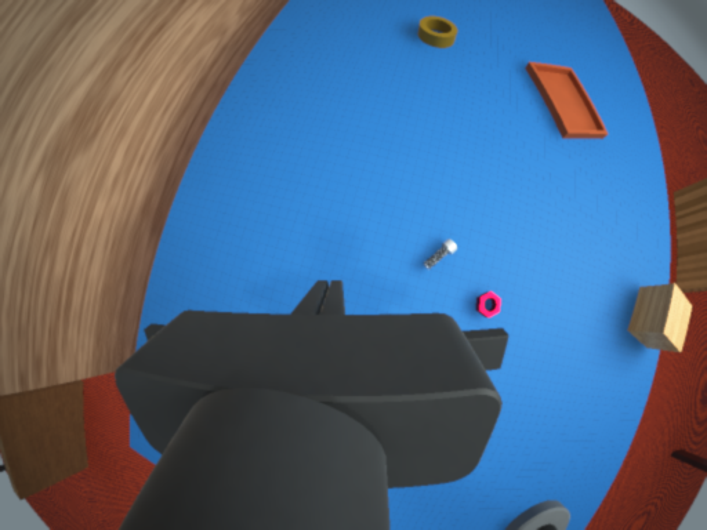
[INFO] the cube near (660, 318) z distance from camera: 173 millimetres.
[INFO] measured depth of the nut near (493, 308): 225 millimetres.
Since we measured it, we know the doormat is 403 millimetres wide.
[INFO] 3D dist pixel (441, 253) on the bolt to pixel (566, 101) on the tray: 277 millimetres.
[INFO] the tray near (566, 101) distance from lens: 250 millimetres.
